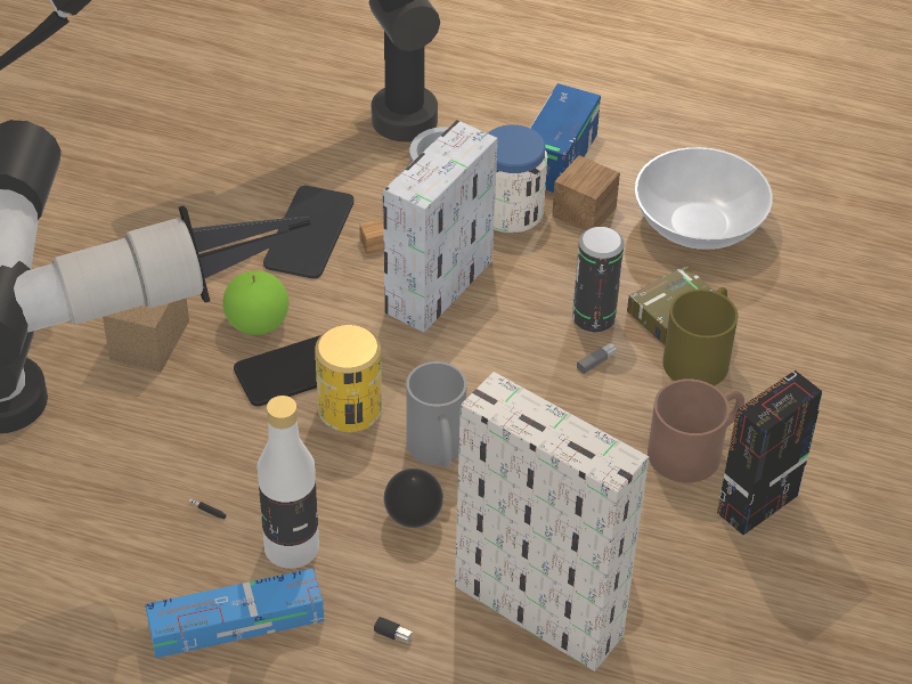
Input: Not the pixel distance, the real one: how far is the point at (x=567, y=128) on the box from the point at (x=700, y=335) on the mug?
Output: 0.41 meters
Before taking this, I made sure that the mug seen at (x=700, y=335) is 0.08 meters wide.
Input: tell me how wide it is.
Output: 0.08 meters
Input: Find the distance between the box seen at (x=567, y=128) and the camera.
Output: 2.55 meters
